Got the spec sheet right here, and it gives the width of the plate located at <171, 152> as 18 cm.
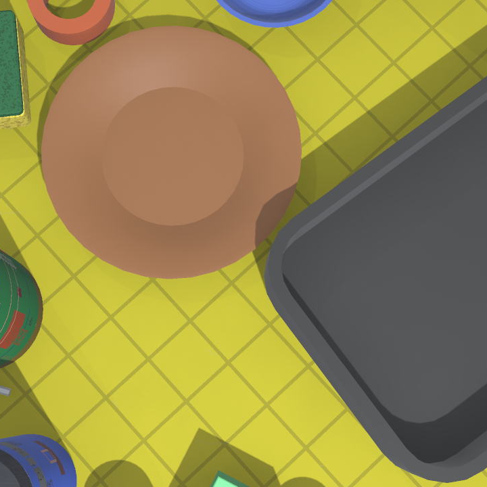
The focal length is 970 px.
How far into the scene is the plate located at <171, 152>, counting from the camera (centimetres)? 69.5 centimetres
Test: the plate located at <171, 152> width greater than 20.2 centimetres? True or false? False
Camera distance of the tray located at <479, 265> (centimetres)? 68.3 centimetres
